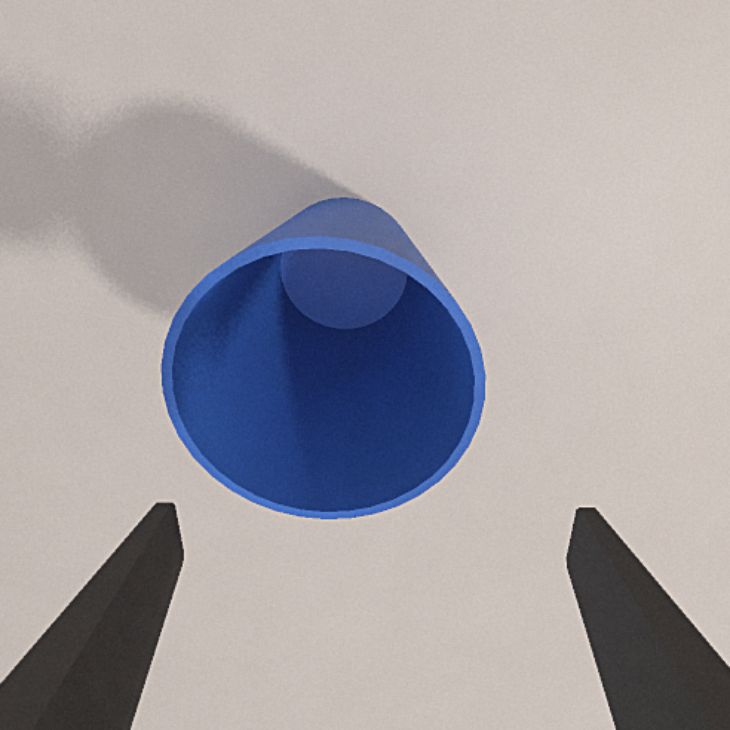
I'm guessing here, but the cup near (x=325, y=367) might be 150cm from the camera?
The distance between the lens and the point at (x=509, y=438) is 30.3cm.
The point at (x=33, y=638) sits 38.4cm from the camera.
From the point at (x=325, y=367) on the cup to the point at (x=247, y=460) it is 6.9cm.
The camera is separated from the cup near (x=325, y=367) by 24.5cm.
